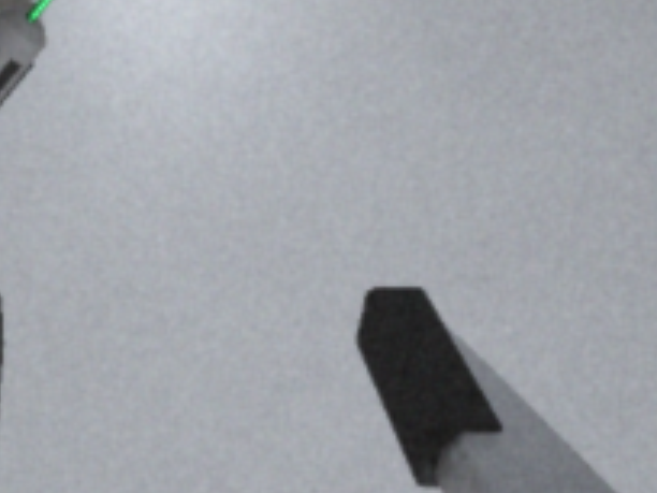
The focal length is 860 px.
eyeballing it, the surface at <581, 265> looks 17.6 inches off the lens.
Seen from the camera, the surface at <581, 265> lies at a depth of 13.4 inches.
